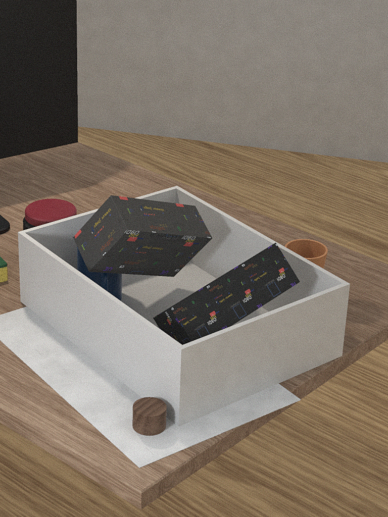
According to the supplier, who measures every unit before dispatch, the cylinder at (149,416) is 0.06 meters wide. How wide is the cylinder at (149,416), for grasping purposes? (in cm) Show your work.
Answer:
True size = 6.0 cm (as stated)
So the width is 6.0 cm.
